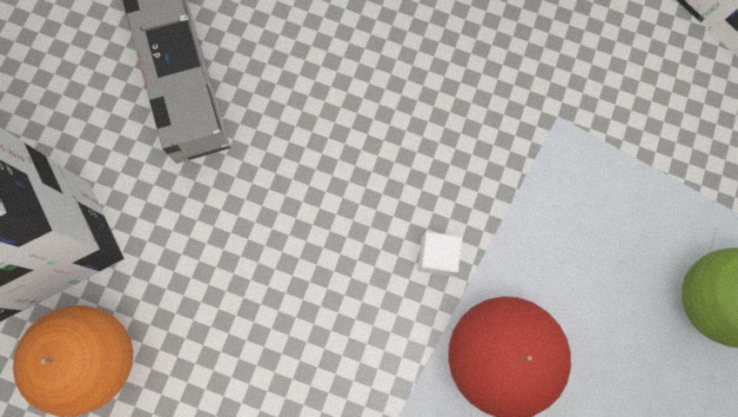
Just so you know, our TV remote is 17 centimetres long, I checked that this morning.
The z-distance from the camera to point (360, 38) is 47.2 centimetres.
